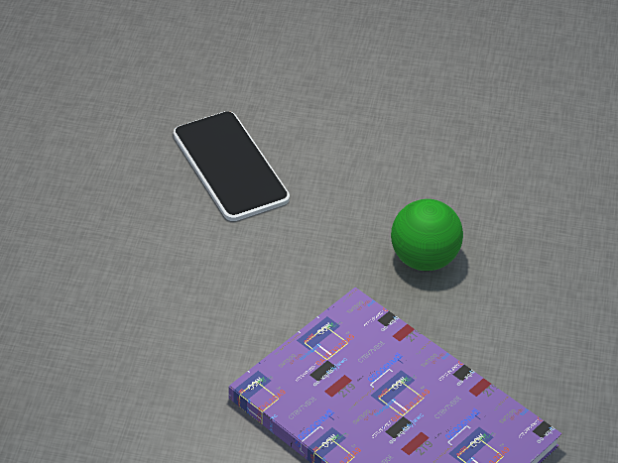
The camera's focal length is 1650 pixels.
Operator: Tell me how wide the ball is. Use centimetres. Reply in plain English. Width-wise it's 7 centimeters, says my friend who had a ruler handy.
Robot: 7 centimeters
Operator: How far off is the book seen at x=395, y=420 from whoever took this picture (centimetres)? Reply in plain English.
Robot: Depth: 152 centimeters.
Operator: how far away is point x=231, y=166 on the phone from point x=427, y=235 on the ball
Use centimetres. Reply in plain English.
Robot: Straight line: 25 centimeters.
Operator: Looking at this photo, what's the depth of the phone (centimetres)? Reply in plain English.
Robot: It's 175 centimeters away.
